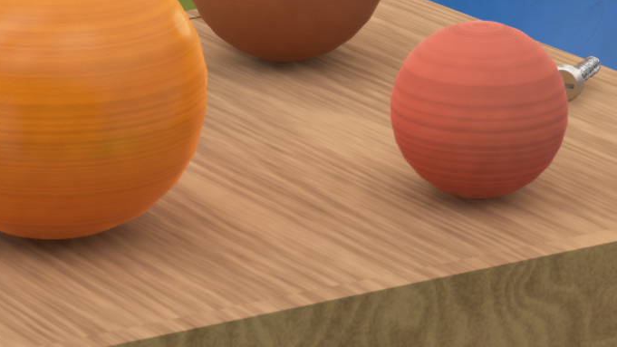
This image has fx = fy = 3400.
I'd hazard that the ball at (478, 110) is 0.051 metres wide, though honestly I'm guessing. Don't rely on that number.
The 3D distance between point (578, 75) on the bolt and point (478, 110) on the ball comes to 0.108 metres.
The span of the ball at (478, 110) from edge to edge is 0.042 metres.
